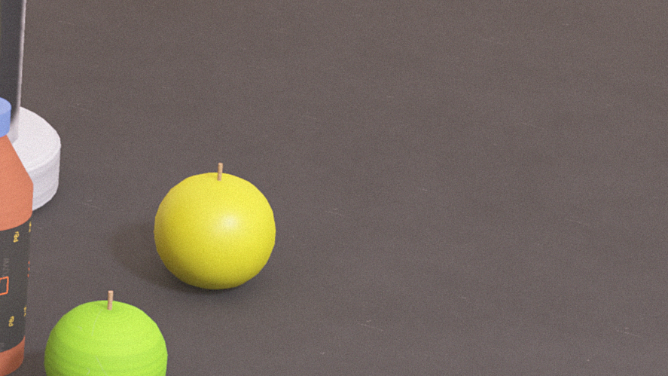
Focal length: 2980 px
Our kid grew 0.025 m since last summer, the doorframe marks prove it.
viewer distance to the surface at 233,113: 1.97 m.
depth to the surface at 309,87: 2.03 m.
